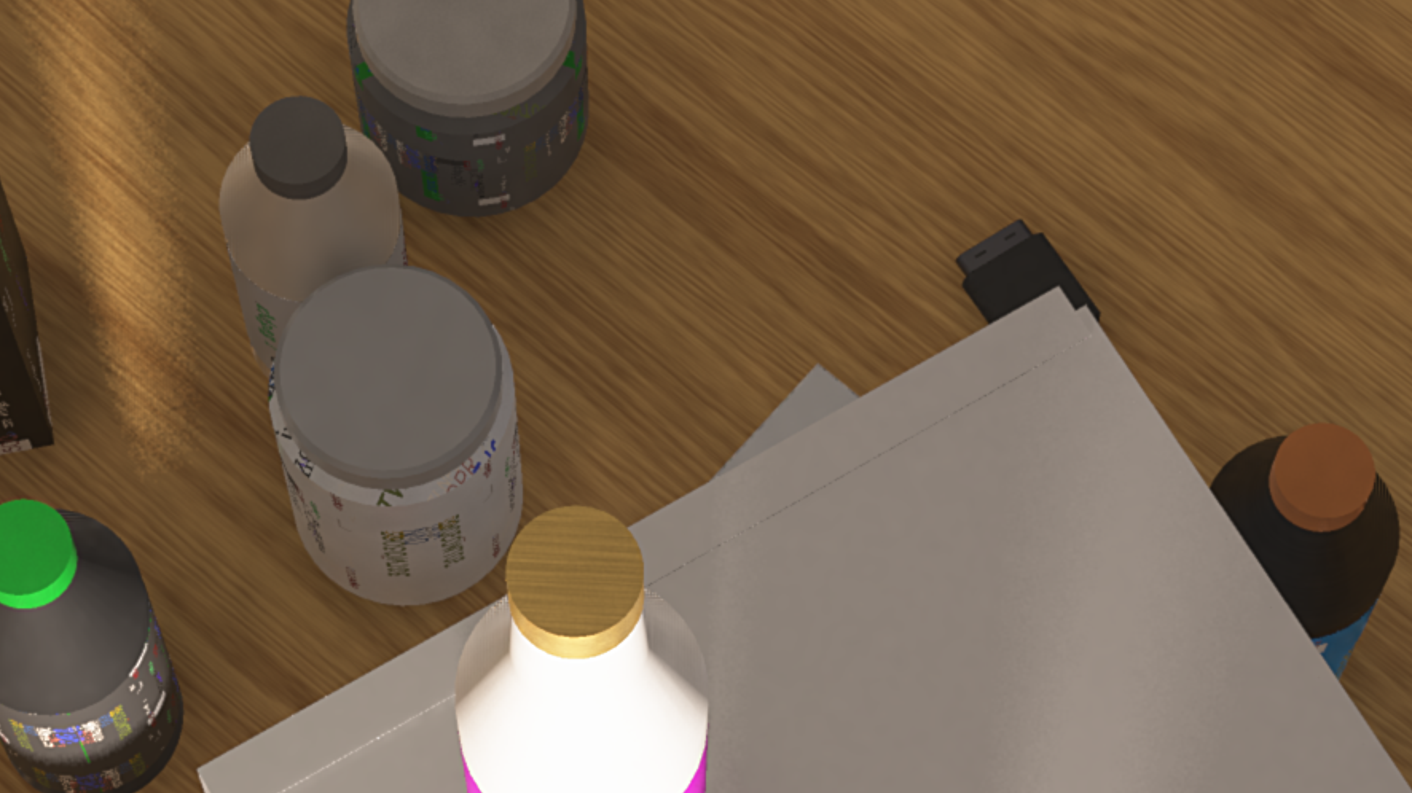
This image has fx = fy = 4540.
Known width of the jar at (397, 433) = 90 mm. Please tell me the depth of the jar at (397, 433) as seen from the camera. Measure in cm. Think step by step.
Physical span = 9.0 cm (given)
Edge pixels: (283, 461), (516, 407)
Span in the image = sqrt((516 - 283)**2 + (461 - 407)**2) = 239 px
Depth = focal length * physical span / span in the image = 4540 * 9.0 / 239 = 171.0 cm
